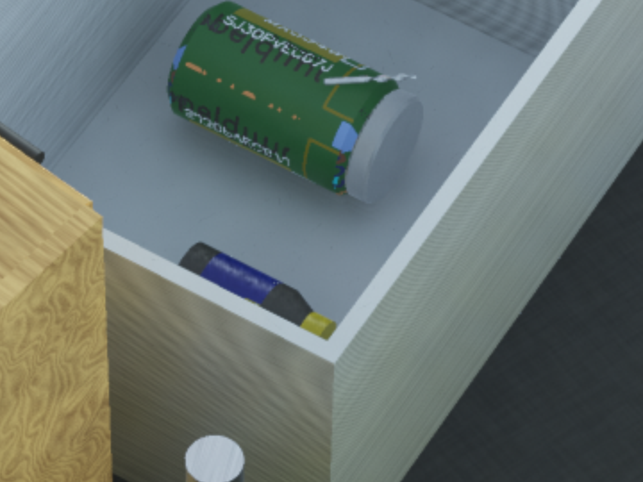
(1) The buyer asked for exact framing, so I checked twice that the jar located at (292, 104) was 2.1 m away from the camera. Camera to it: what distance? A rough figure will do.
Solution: That's 2.1 m.
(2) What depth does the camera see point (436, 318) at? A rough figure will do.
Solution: It's 2 m away.
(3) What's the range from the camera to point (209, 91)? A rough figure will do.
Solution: 2.1 m from the camera.
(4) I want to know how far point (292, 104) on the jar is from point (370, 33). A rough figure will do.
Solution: I get 0.1 m.
